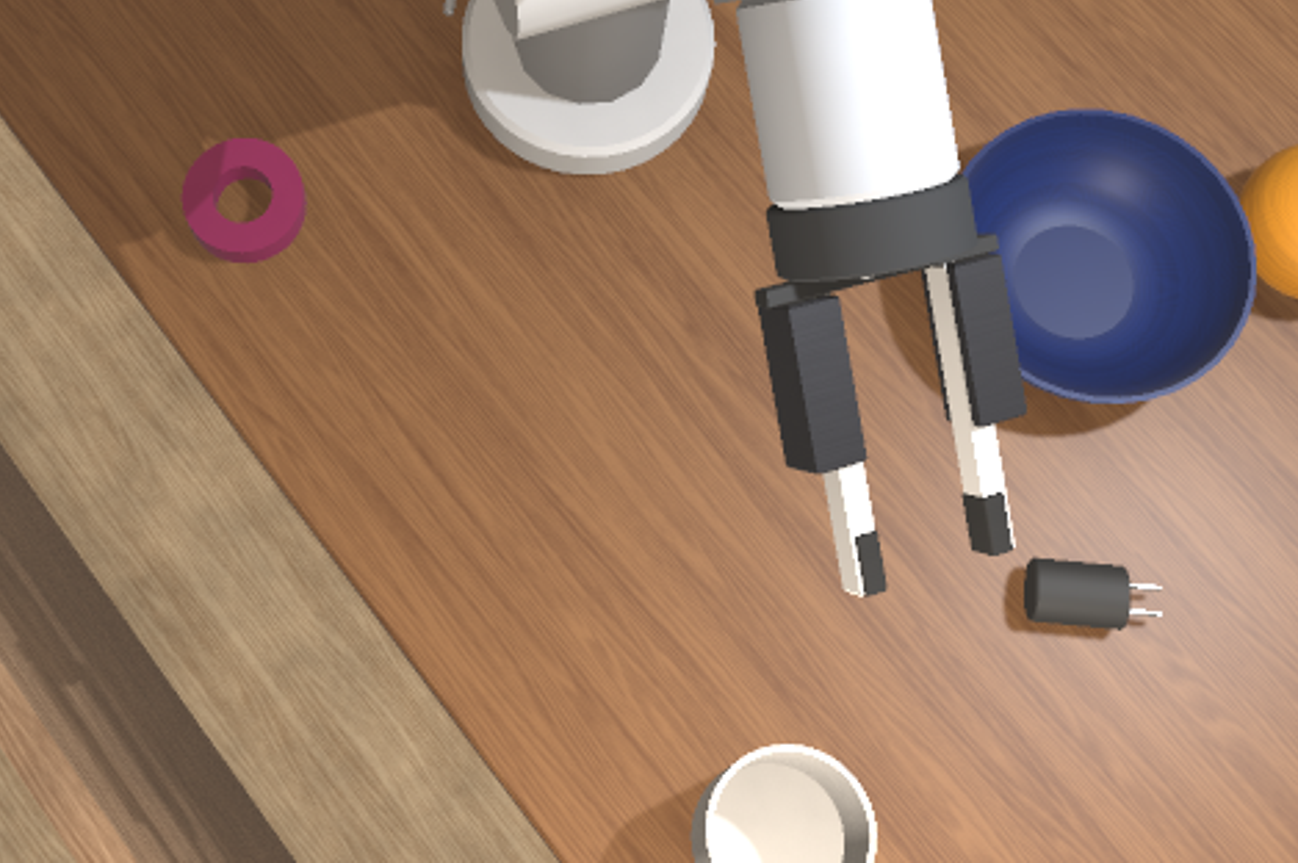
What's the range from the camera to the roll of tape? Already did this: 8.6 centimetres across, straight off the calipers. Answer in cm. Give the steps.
True span = 8.6 cm (your figure)
Opposite edges: (184, 200), (305, 200)
Apparent span = 305 - 184 = 121 px
Focal length ≈ 2040 px
Distance = focal length · true span / apparent span = 2040 · 8.6 / 121 = 145.0 cm
